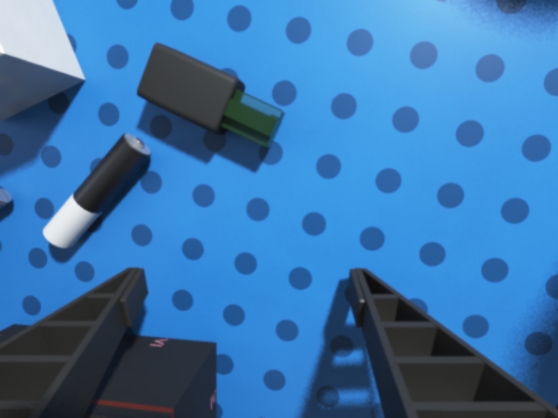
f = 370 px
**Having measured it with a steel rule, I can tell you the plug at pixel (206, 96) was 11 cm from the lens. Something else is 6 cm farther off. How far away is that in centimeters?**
17

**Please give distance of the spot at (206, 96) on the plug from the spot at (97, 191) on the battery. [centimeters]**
4.8

